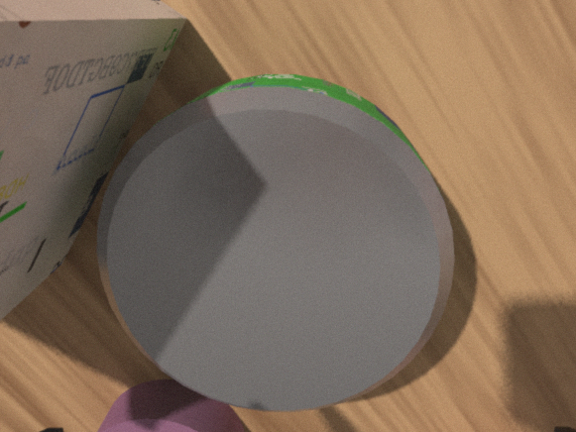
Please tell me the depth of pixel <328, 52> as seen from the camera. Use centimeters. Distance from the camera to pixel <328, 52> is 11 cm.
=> 11 cm.
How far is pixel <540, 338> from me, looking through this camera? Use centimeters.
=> 12.9 cm.
